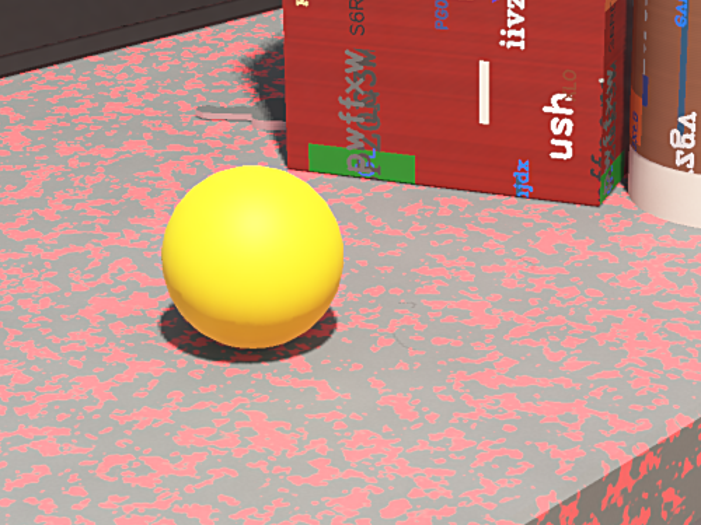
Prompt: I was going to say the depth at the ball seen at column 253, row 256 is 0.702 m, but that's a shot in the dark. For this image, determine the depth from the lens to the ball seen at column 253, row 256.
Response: Roughly 0.516 m

